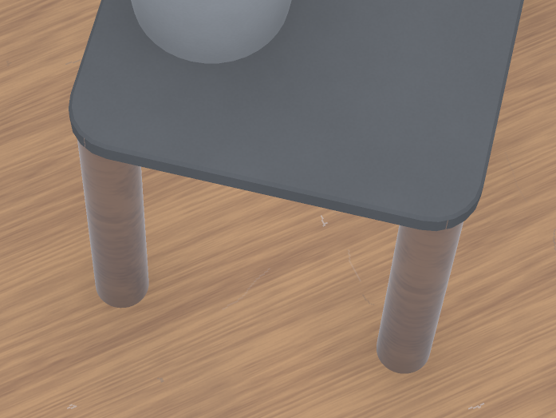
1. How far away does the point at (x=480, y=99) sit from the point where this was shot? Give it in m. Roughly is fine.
0.6 meters
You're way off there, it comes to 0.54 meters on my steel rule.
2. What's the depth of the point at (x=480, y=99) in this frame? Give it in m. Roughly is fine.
0.54 meters
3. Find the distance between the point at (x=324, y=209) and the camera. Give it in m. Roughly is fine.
0.64 meters
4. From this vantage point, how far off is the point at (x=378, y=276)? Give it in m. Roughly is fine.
0.63 meters
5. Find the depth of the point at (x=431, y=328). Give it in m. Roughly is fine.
0.59 meters
